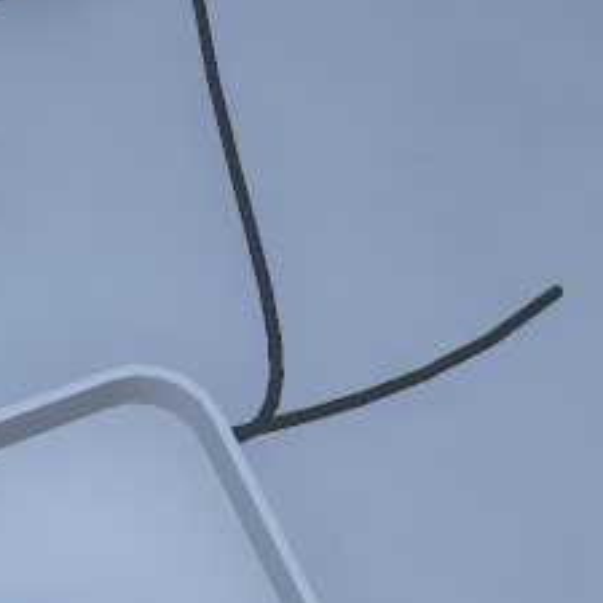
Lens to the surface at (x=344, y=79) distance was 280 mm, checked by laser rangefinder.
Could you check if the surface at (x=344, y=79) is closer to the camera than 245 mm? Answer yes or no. no
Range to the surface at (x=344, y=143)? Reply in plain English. That's 268 mm.
